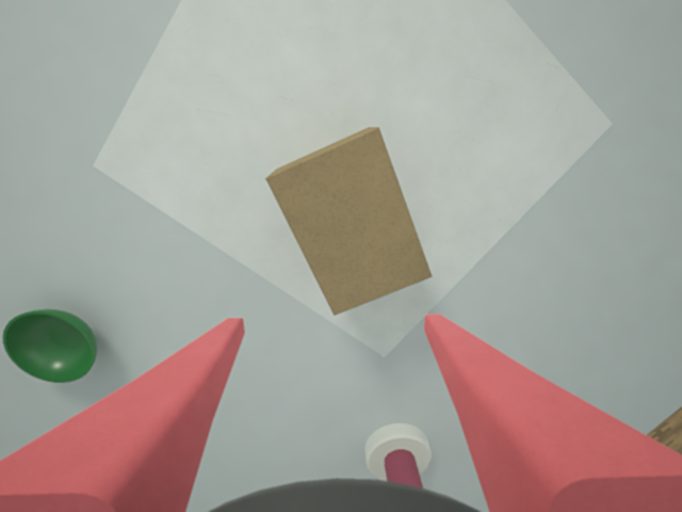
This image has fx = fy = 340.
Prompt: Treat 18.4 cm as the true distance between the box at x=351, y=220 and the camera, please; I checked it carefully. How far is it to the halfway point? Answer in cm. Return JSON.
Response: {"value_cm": 9.2}

